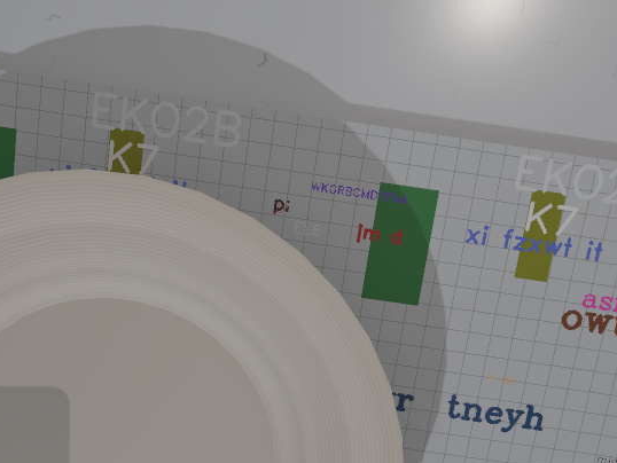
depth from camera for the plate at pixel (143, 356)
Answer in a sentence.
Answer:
The depth of the plate at pixel (143, 356) is 19.3cm.
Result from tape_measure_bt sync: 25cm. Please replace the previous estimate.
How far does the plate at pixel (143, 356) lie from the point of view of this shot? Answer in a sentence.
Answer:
The plate at pixel (143, 356) sits 25cm from the camera.
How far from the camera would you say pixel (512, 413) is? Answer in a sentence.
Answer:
Relative to the camera, pixel (512, 413) sits at a depth of 26.2cm.
